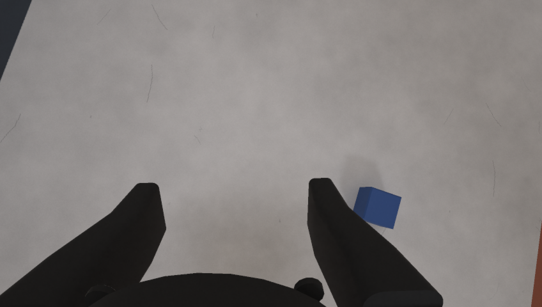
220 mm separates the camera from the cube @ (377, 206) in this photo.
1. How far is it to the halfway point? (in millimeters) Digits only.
110
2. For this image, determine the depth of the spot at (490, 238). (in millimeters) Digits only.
251
